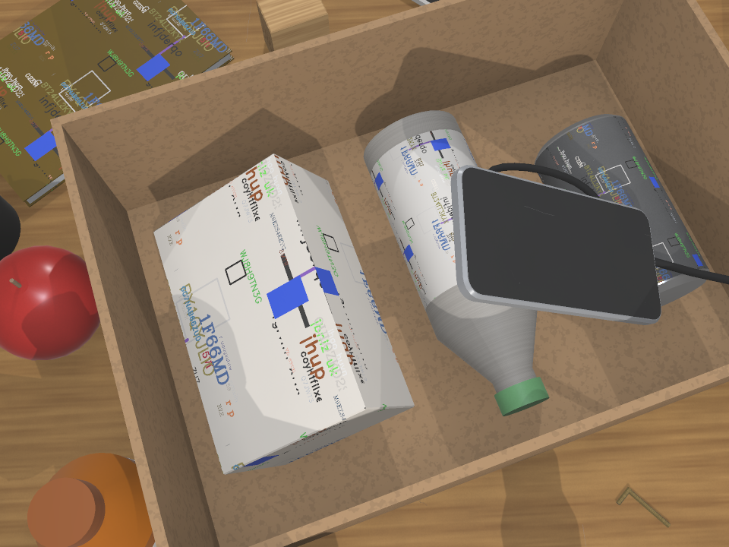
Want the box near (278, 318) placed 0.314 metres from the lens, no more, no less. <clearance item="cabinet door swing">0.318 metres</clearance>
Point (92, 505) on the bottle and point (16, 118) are 0.334 metres apart.
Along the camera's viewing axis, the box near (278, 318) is 0.404 metres out.
